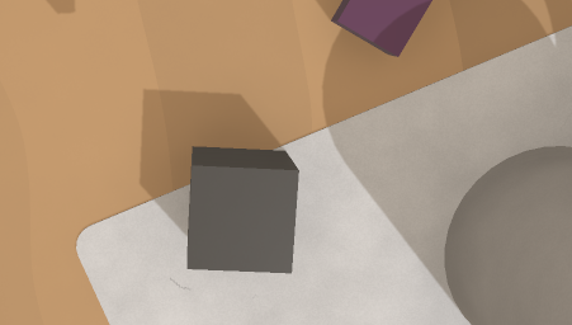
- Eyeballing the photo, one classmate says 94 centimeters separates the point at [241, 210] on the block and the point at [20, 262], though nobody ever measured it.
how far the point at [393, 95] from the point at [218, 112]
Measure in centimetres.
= 7
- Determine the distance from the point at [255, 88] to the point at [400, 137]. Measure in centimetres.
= 6
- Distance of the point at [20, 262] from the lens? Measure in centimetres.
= 29
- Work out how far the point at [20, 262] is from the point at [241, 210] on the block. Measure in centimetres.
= 10
